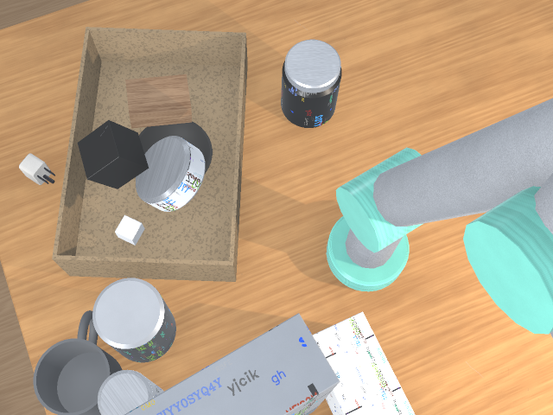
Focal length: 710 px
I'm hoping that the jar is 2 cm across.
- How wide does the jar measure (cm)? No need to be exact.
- 7 cm
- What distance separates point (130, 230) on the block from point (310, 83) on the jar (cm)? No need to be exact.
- 28 cm
